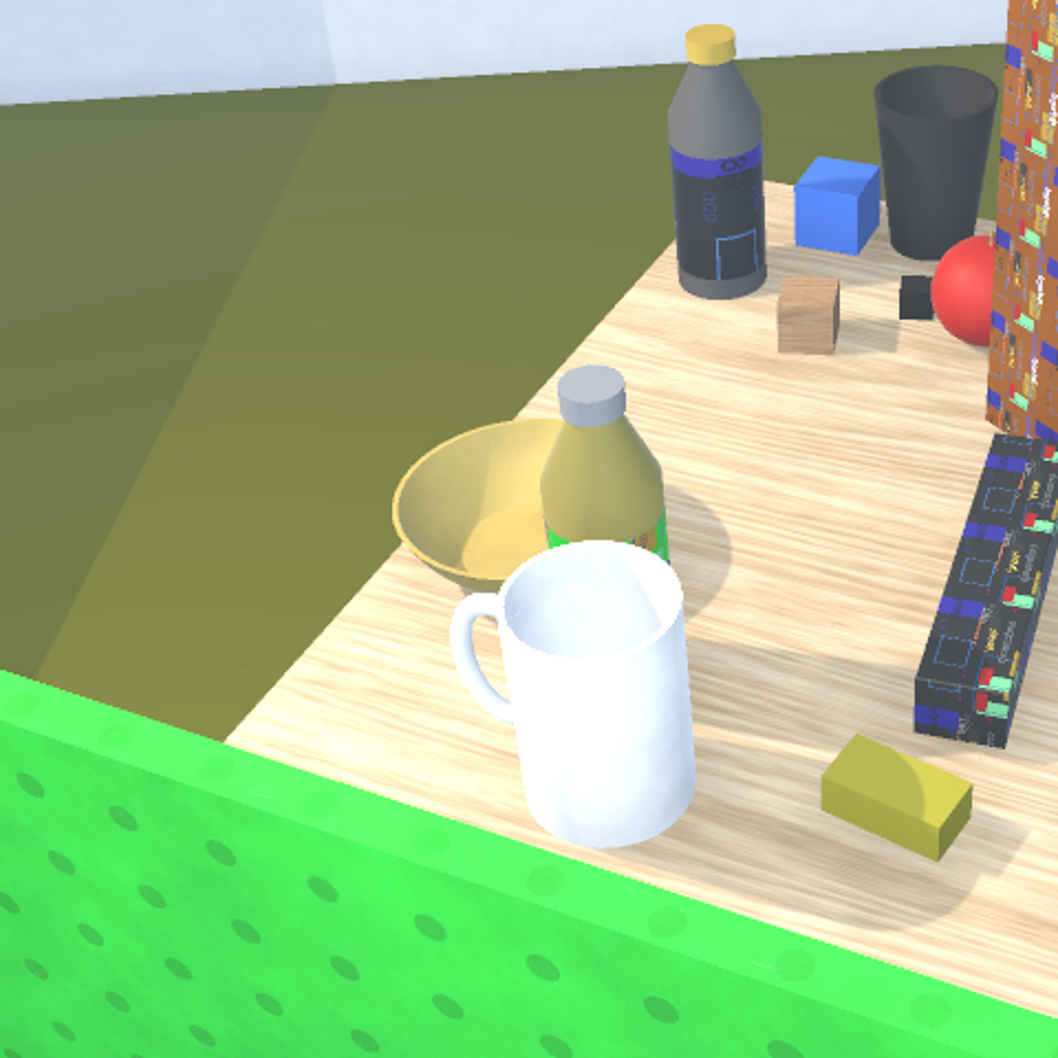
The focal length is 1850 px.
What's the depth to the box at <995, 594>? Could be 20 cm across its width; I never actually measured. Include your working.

Physical size ≈ 4.7 cm
Edges: (949, 576), (1042, 600)
Size in pixels = √((1042 - 949)² + (600 - 576)²) = 96 px
Distance = focal length × physical size / size in pixels = 1850 × 4.7 / 96 = 90.6 cm
